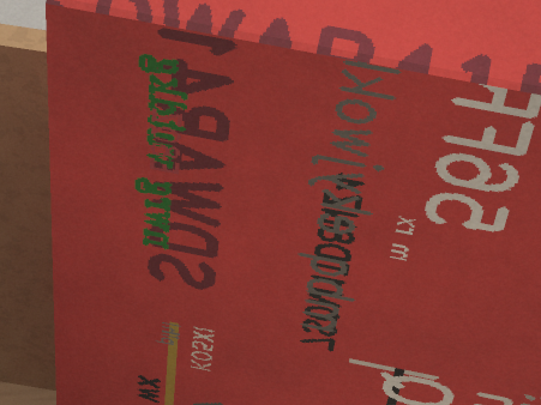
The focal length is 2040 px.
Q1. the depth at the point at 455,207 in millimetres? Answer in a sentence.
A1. The camera is separated from the point at 455,207 by 302 millimeters.

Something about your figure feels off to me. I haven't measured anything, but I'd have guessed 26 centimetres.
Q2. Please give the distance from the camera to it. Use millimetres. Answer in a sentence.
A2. The point at 455,207 sits 302 millimeters from the camera.

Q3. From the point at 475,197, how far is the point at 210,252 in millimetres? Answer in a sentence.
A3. The point at 475,197 and the point at 210,252 are 47 millimeters apart.

